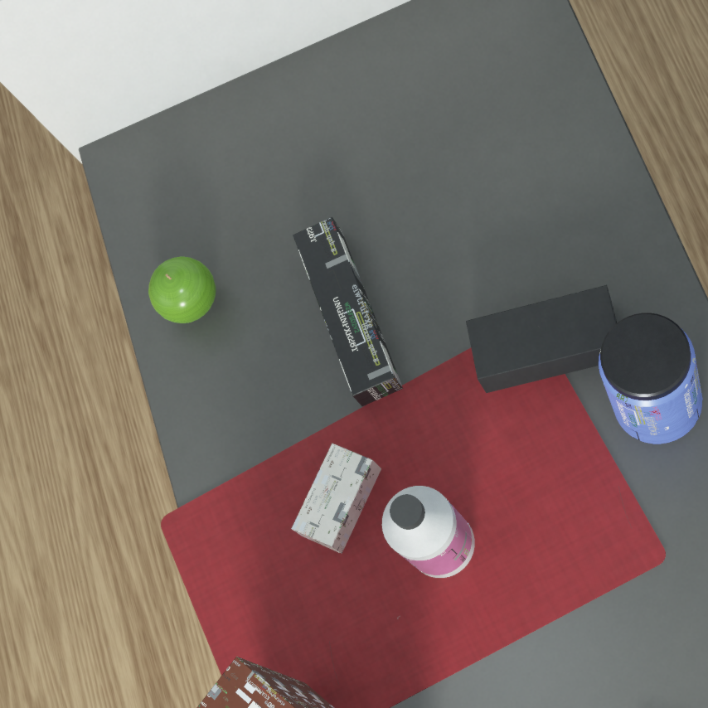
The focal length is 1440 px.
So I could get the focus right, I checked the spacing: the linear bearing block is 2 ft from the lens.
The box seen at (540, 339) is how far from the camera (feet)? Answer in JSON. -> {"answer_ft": 4.7}
